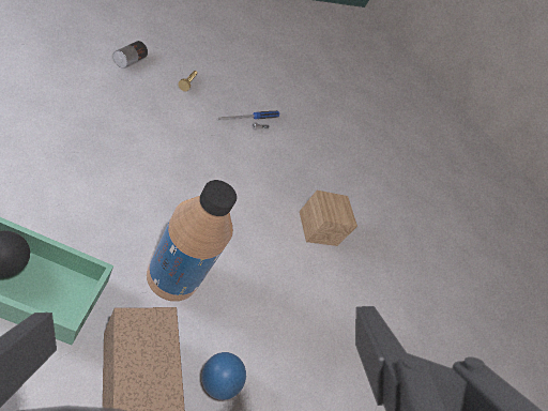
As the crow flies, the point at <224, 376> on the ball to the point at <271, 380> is 8 centimeters.
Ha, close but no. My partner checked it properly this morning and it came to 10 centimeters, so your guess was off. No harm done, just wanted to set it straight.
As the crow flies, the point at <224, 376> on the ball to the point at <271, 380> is 10 centimeters.
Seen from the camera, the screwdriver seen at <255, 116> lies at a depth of 88 centimeters.
